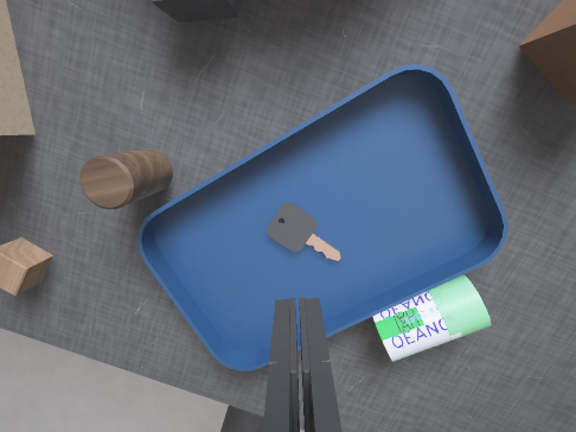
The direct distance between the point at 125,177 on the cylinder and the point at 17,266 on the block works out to 11.1 cm.
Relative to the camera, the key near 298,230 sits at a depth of 21.2 cm.
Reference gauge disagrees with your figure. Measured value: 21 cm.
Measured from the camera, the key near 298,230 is 21 cm away.
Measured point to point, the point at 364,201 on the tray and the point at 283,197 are 4.8 cm apart.
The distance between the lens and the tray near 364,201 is 20.5 cm.
